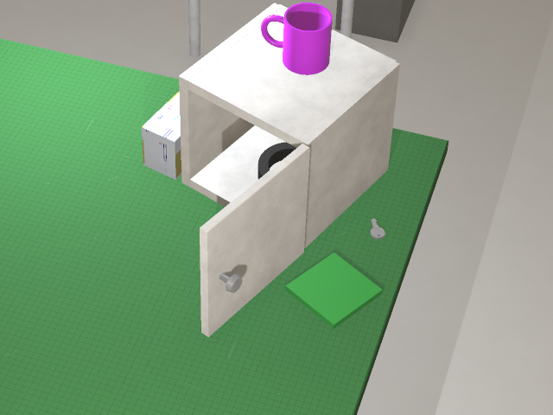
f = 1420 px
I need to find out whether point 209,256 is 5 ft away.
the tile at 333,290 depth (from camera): 7 ft
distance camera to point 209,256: 6 ft
